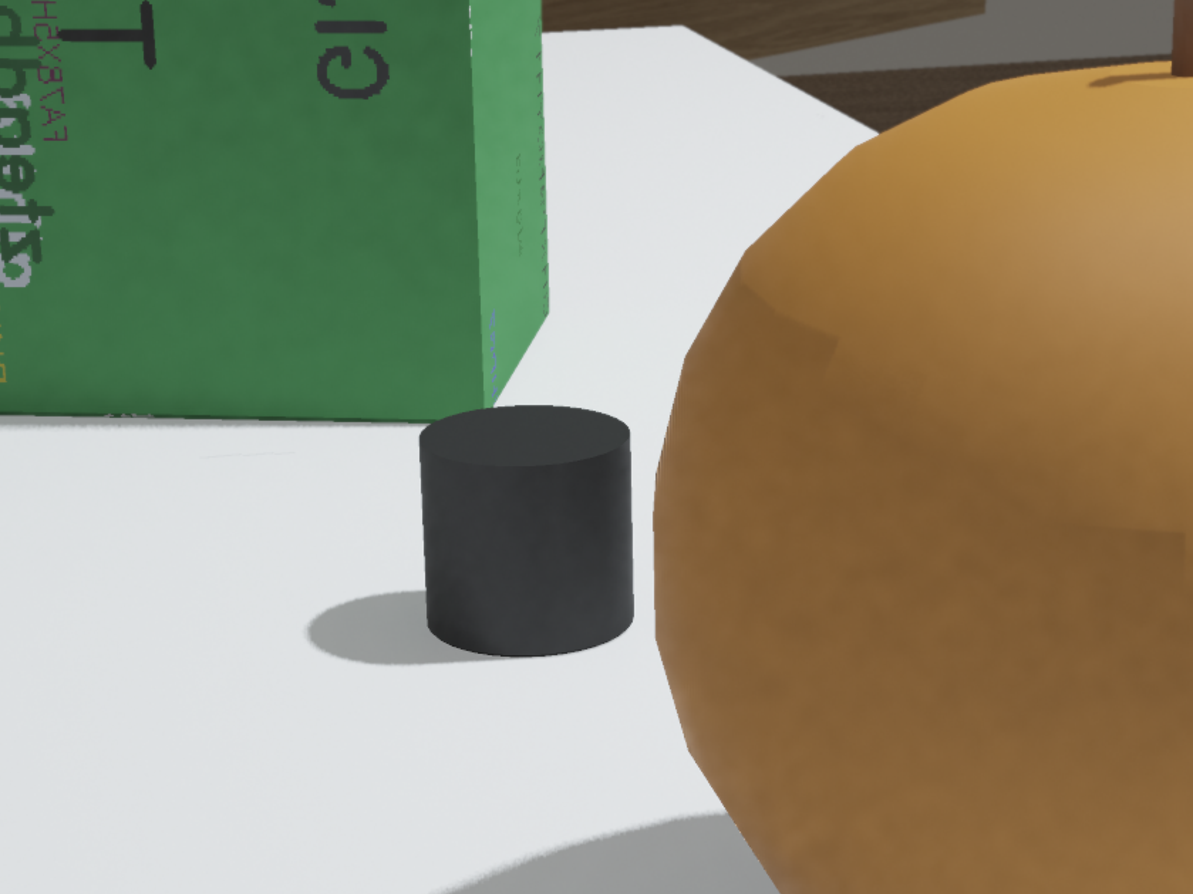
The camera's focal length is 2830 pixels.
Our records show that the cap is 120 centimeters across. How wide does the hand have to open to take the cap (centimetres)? I think there's been a mix-up: it looks like 2.1 centimeters, not 120 centimeters.
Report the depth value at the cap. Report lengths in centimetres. Somewhere near 28.5 centimeters.
